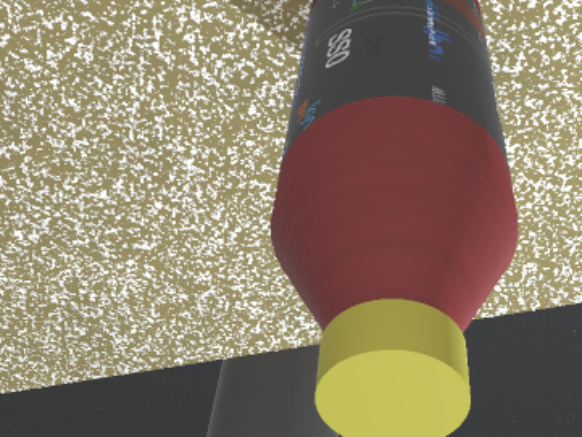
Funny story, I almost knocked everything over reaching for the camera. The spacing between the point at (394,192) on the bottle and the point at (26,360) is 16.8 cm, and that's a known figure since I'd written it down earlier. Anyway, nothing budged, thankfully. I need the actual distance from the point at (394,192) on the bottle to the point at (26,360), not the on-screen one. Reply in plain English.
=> No need to estimate: it's 16.8 cm.
